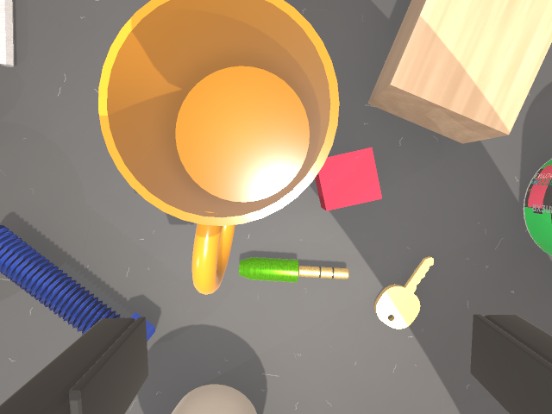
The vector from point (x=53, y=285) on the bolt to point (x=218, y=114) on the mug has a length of 131 millimeters.
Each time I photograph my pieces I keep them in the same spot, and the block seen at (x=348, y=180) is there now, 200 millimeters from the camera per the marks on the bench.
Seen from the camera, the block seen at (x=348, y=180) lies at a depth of 200 millimeters.
